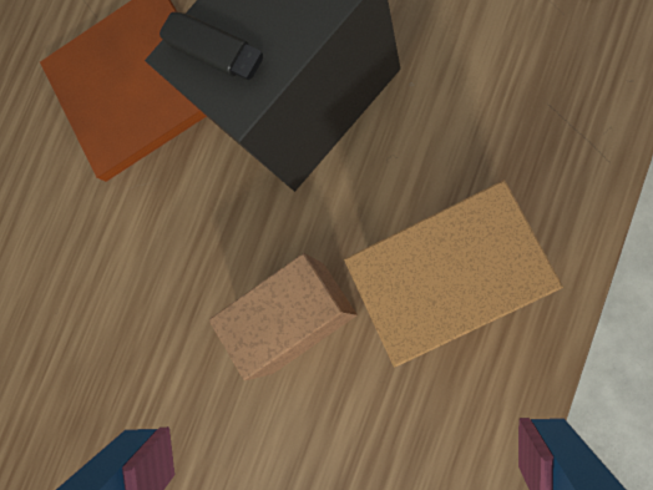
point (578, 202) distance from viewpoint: 0.269 m
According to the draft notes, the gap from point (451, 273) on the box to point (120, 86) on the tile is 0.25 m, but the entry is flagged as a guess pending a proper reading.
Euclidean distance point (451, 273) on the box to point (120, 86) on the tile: 0.269 m
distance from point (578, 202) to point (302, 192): 0.165 m
